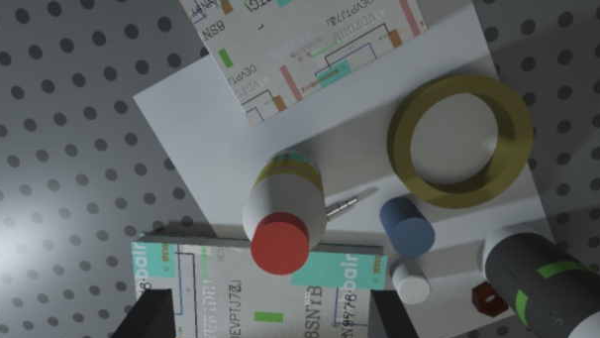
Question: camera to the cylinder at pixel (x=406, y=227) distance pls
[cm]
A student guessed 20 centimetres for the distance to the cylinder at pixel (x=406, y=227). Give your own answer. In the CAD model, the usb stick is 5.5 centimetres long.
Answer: 25.4

